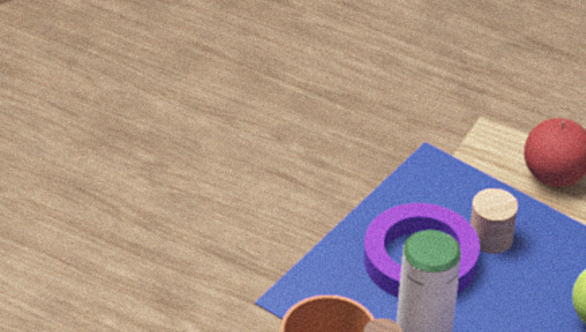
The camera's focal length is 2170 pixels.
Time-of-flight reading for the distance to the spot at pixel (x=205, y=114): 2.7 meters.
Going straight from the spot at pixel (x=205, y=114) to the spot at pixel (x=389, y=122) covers 0.2 meters.
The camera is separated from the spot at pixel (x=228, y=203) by 2.6 meters.
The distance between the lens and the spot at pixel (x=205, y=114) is 2.7 meters.
